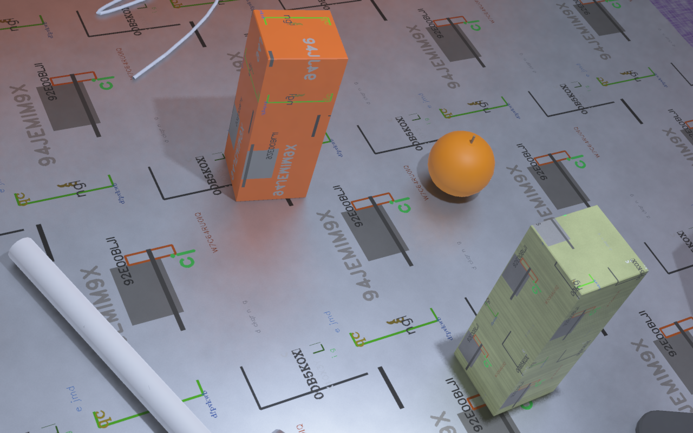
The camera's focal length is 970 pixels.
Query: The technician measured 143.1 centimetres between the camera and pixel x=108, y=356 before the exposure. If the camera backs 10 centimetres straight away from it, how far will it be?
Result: 153.1 centimetres.
